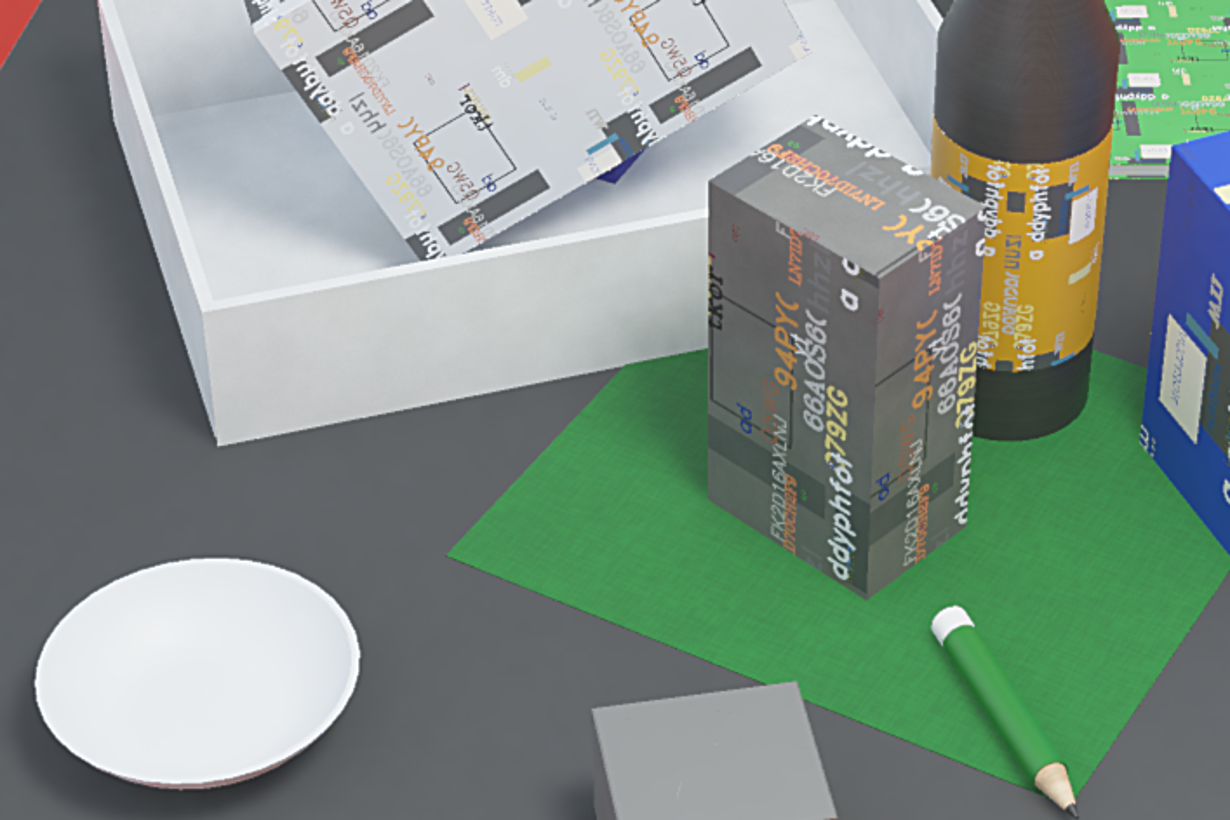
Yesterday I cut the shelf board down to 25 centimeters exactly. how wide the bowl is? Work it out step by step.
Depth ≈ 136.0 cm
Edges: (37, 673), (357, 673)
Size in the image = 357 - 37 = 320 px
Focal length ≈ 3430 px
True size = depth * size in the image / focal length = 136.0 * 320 / 3430 = 12.7 cm
